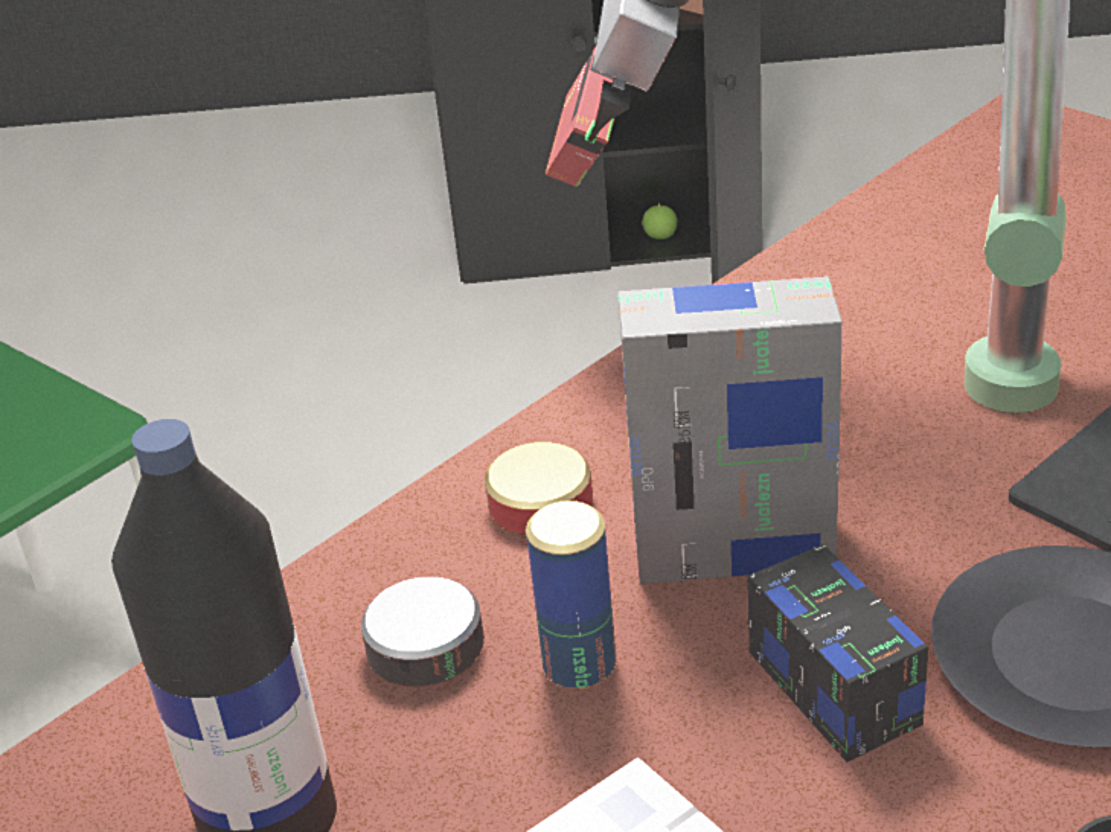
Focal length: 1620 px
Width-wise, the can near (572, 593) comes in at 5 cm.
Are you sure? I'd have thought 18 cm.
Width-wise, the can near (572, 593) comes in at 5 cm.
